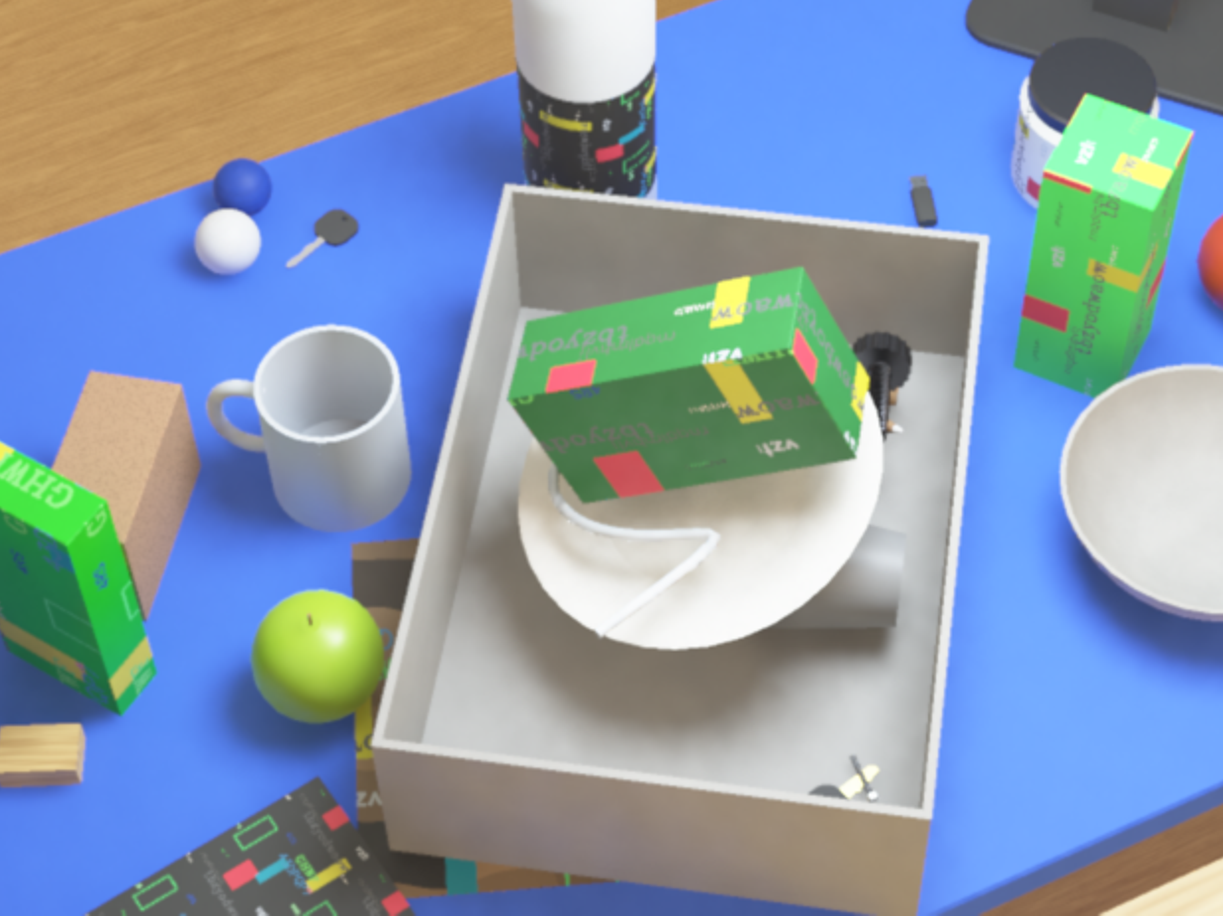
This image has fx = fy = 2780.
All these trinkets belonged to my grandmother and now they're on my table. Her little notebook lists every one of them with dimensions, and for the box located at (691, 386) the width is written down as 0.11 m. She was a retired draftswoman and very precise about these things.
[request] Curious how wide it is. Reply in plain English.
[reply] 0.11 m
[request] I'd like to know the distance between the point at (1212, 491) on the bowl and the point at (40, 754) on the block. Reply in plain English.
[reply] I get 0.7 m.
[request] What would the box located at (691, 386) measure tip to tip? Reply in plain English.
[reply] It's 0.18 m long.
